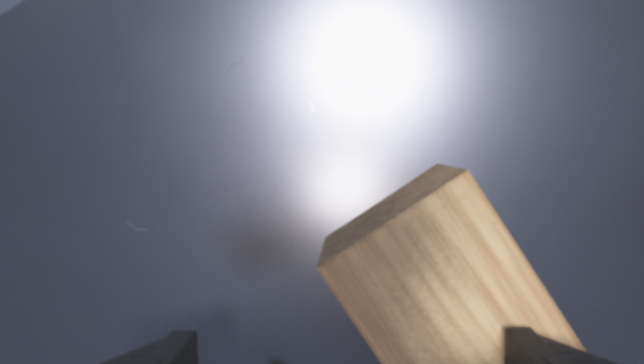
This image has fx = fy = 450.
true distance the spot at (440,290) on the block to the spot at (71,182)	12 cm.
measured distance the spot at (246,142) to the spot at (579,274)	12 cm.
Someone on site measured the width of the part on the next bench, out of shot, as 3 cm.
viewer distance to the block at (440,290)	11 cm.
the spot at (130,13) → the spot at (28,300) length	10 cm.
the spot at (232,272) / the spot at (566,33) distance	13 cm.
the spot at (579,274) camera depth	15 cm.
